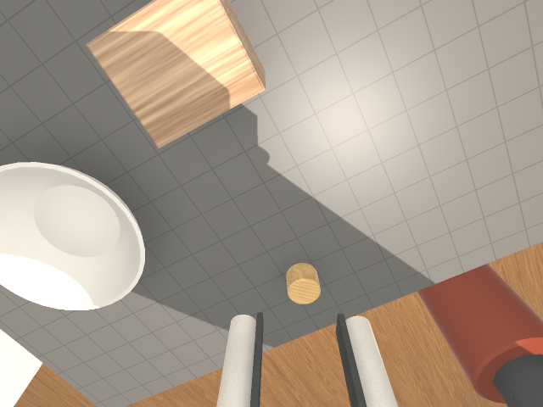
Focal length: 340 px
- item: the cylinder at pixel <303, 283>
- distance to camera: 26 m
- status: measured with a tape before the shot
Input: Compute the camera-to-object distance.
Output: About 25.9 cm, going by the photo. Is 26 m a typo?
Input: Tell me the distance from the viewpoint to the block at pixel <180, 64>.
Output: 13.8 cm
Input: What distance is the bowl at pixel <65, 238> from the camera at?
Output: 25.8 cm
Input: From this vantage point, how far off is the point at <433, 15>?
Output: 19.9 cm
